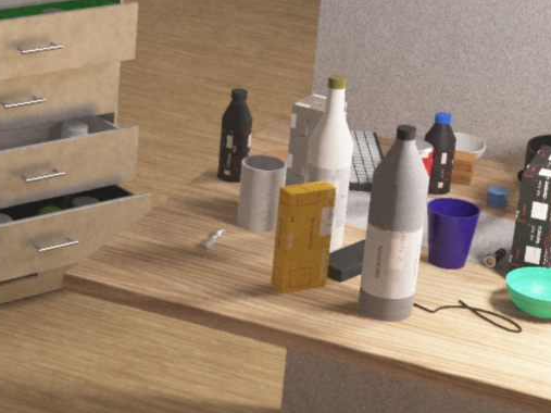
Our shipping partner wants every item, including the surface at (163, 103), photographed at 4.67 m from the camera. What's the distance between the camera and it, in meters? 6.2 m
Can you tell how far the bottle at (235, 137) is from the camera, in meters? 3.33 m
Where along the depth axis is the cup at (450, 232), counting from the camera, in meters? 3.04 m
